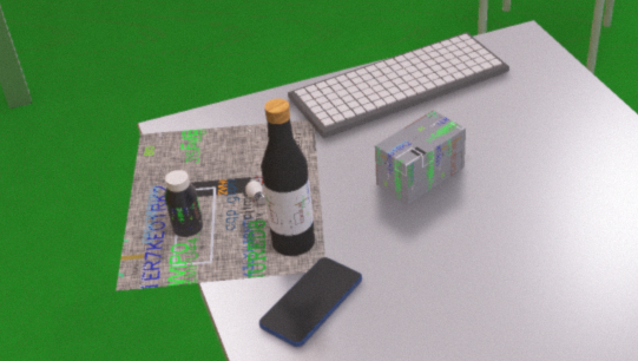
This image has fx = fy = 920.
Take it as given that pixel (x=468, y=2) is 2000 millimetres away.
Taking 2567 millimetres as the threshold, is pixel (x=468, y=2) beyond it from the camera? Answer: no
